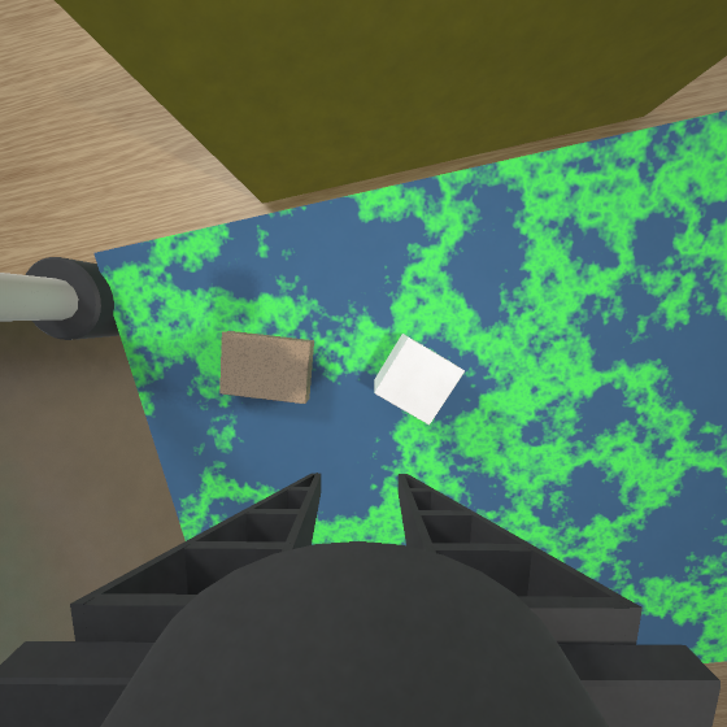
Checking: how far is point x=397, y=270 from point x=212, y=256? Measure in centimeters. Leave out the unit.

20.6

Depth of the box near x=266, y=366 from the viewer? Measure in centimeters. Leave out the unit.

32.8

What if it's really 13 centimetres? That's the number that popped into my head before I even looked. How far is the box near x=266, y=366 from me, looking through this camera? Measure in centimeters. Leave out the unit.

32.8

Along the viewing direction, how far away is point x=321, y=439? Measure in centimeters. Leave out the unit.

36.4

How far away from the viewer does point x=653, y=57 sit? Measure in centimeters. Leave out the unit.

67.5

